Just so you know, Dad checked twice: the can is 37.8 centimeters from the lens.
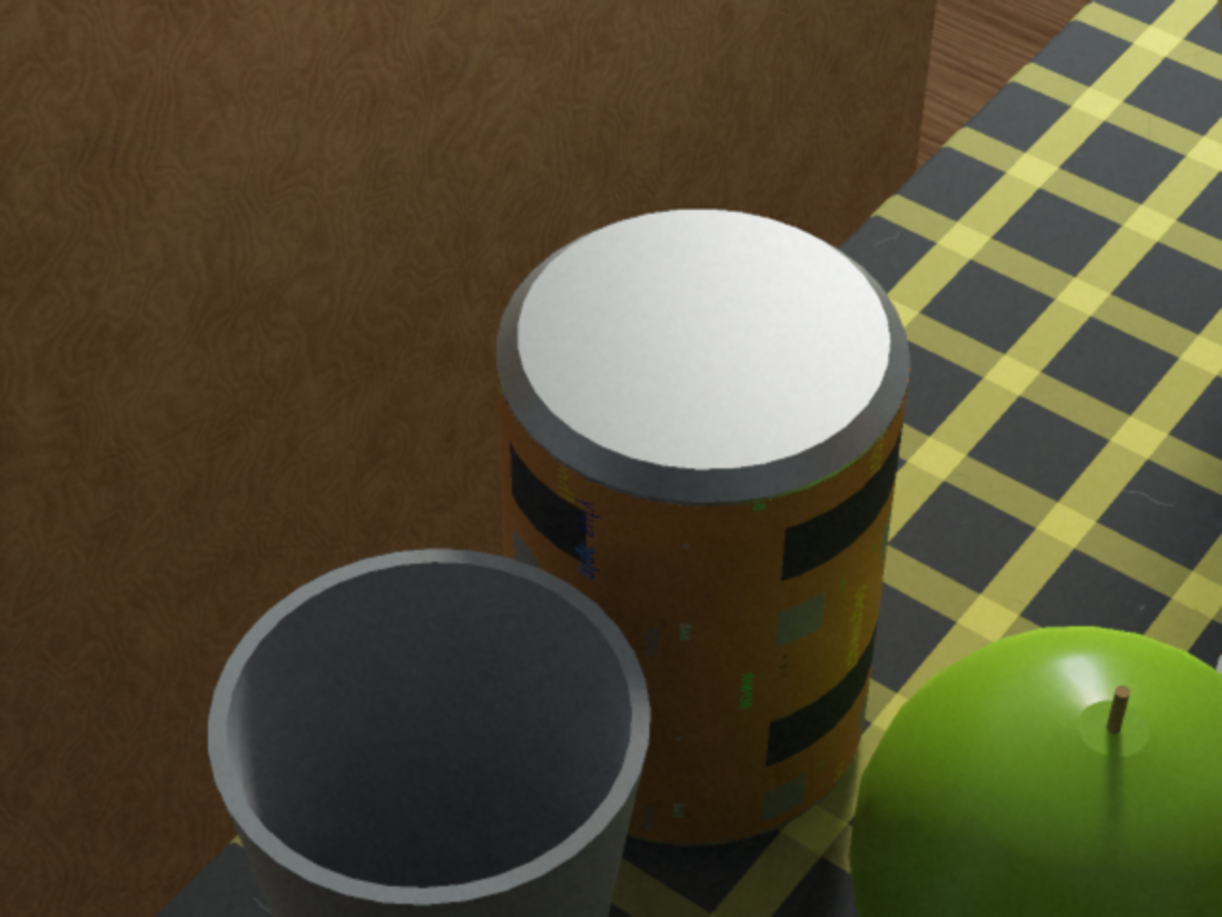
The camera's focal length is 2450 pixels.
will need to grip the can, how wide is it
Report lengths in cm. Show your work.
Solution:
Distance ~ 37.8 cm (as stated)
Edge pixels: (503, 528), (888, 528)
Size in pixels = 888 - 503 = 385 px
Real size = distance * size in pixels / focal length = 37.8 * 385 / 2450 = 5.9 cm
